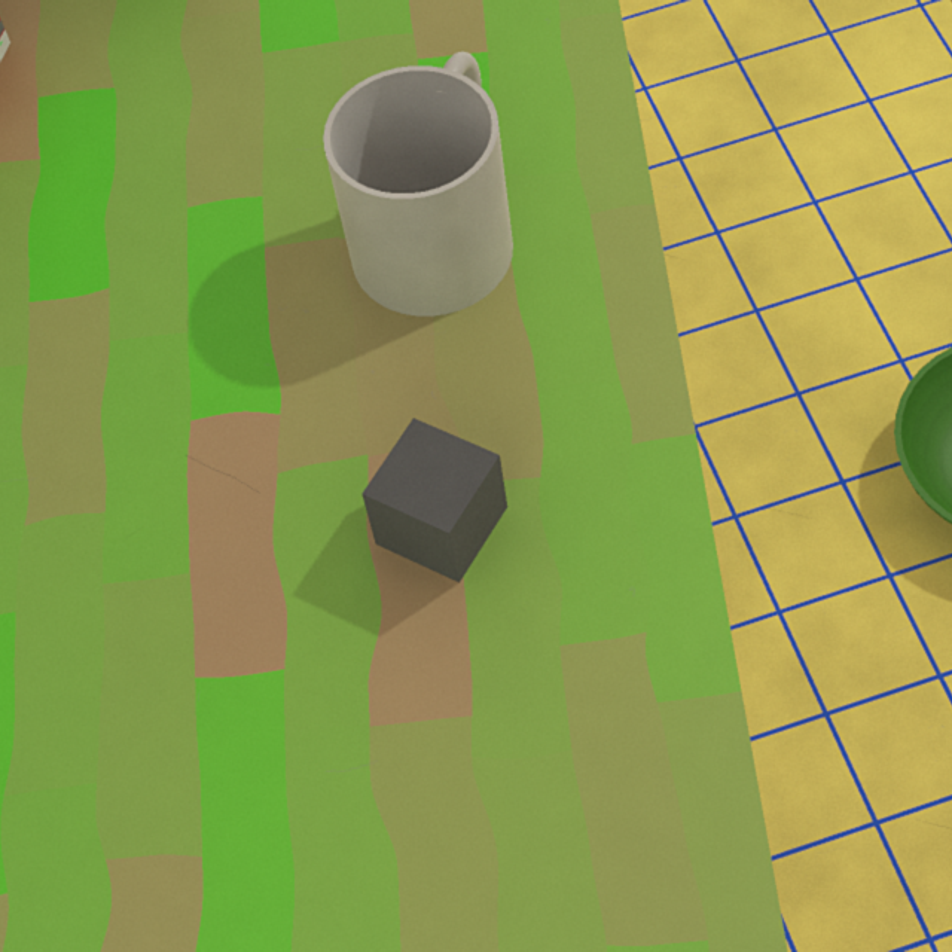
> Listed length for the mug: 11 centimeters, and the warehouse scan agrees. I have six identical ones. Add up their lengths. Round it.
It works out to 66 centimeters.
